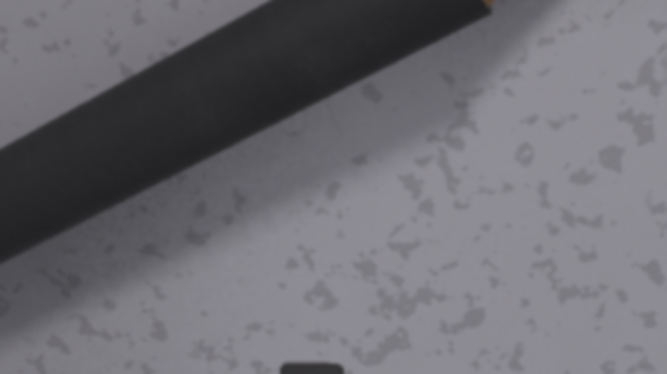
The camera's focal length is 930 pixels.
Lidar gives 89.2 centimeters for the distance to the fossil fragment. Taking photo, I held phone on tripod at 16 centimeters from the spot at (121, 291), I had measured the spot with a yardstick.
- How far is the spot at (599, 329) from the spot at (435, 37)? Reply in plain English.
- It comes to 6.2 centimeters.
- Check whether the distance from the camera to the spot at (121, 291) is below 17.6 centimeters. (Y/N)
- Y.
